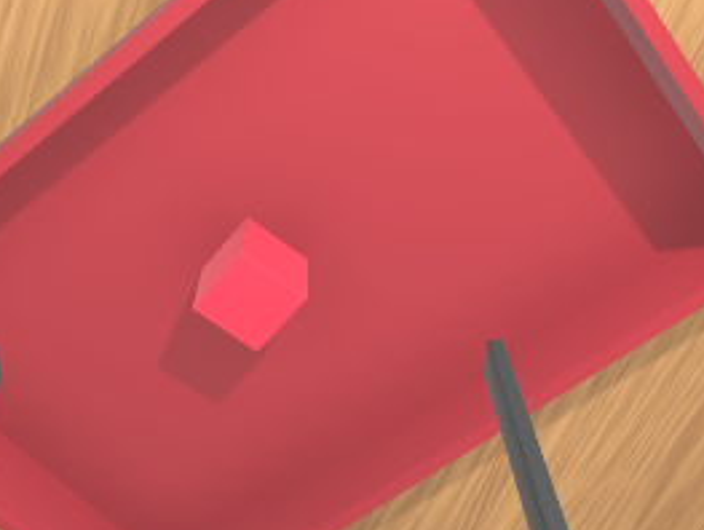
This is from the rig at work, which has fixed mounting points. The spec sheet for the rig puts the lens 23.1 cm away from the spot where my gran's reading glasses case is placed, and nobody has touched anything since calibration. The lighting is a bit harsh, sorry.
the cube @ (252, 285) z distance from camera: 28.9 cm
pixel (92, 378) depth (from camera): 34 cm
